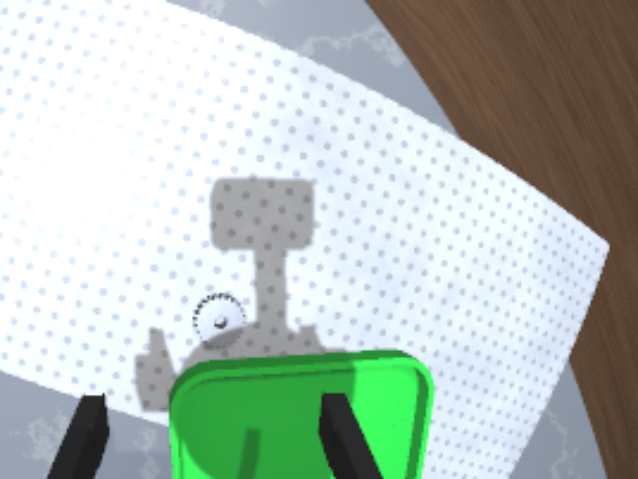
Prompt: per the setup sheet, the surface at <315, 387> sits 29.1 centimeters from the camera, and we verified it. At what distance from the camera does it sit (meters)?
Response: 0.291 m

